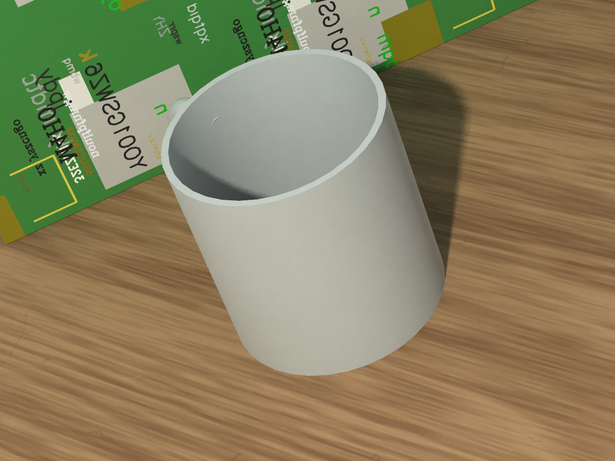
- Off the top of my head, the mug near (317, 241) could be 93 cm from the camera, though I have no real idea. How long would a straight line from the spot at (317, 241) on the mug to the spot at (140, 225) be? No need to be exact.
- approx. 17 cm
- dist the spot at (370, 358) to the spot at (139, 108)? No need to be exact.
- approx. 18 cm
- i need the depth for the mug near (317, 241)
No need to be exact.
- approx. 74 cm
